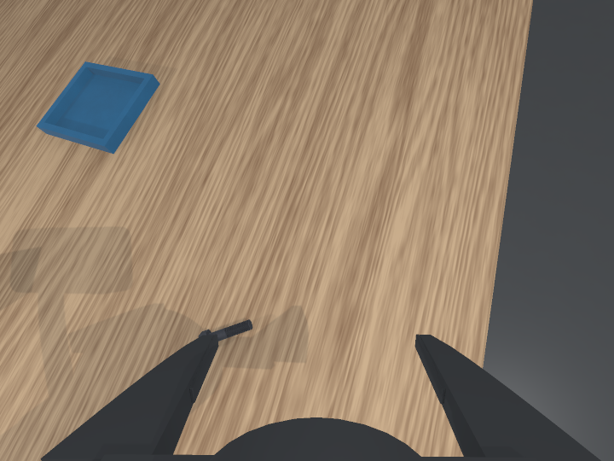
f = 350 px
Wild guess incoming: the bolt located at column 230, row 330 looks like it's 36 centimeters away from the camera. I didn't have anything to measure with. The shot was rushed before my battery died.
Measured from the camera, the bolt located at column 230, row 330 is 25.5 centimeters away.
